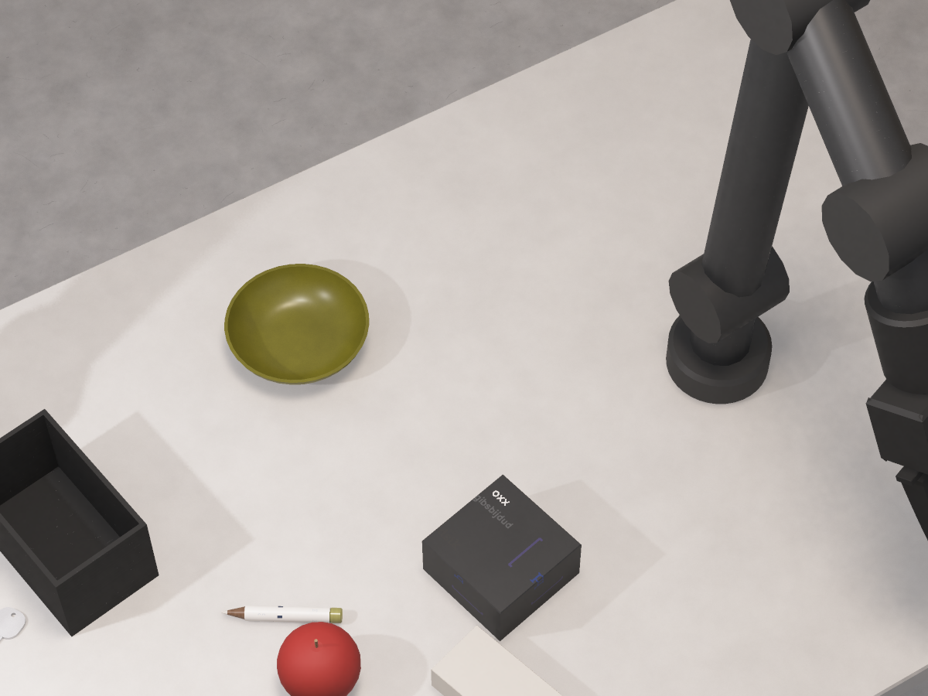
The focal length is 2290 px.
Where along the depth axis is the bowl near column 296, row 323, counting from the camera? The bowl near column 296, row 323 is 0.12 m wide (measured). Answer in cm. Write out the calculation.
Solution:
True span ≈ 12.0 cm, as given
Edge pixels: (224, 324), (368, 324)
Apparent span = 368 - 224 = 144 px
Distance from the camera = focal length · true span / apparent span = 2290 · 12.0 / 144 = 190.8 cm
